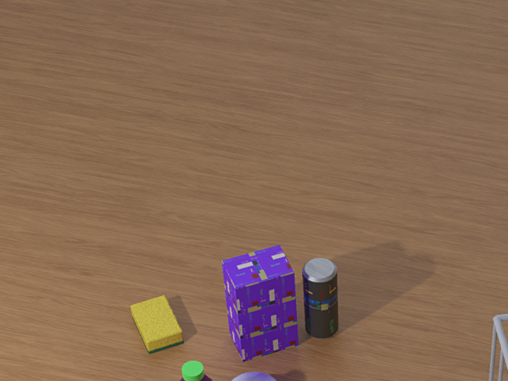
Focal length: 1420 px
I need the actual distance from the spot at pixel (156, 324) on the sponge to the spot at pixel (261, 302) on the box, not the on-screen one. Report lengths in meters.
0.2 m.
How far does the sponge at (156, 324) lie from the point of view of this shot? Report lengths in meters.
2.22 m.
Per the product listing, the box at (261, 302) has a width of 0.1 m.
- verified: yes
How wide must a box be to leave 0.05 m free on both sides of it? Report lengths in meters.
0.2 m.
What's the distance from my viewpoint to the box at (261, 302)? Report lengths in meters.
2 m.
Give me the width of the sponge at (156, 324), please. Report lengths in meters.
0.06 m.
